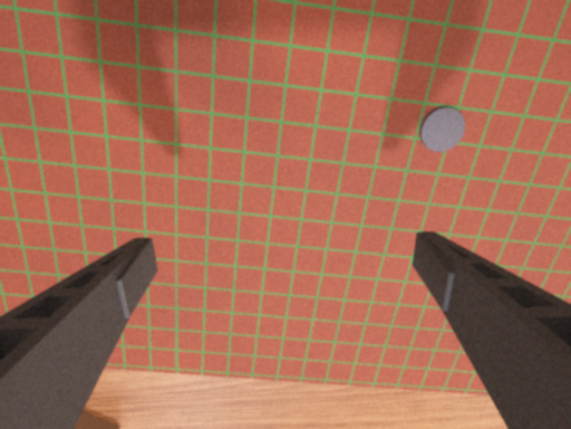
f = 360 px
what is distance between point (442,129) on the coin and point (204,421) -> around 0.24 m
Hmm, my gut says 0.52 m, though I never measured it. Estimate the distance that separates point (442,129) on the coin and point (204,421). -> around 0.24 m
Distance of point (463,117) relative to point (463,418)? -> around 0.214 m
